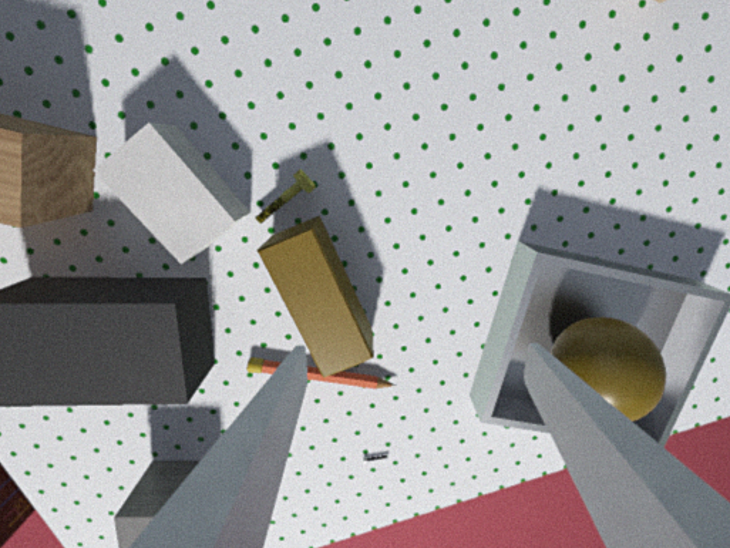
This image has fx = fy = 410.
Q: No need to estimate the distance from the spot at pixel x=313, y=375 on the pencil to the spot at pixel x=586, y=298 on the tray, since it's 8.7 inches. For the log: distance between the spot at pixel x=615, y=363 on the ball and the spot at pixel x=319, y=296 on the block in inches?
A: 7.6 inches.
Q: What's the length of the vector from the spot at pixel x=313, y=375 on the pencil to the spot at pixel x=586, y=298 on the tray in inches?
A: 8.7 inches.
